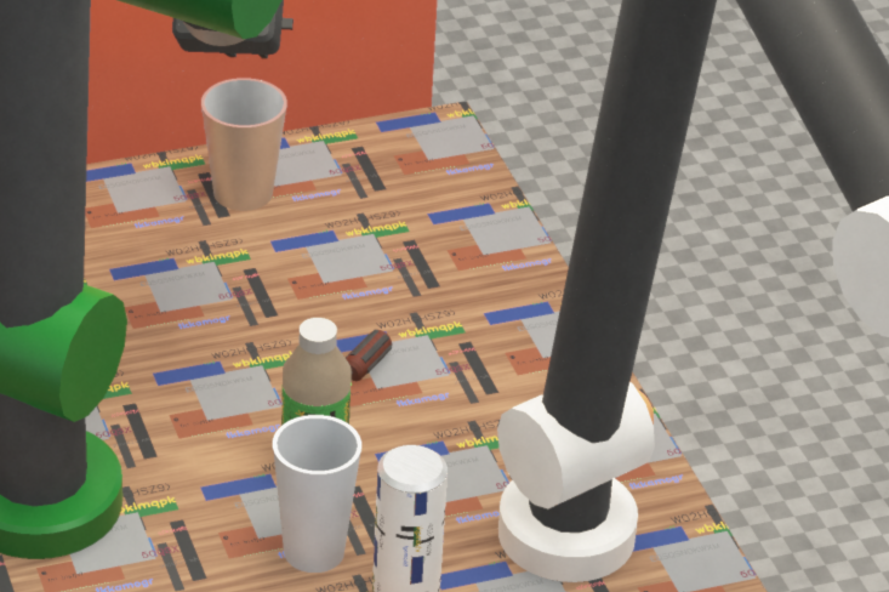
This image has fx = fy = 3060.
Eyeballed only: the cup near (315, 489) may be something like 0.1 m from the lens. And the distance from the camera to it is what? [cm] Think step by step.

True size ≈ 12.5 cm
Edges: (317, 415), (317, 571)
Apparent size = 571 − 415 = 156 px
Depth = focal length × true size / apparent size = 3060 × 12.5 / 156 = 245.2 cm
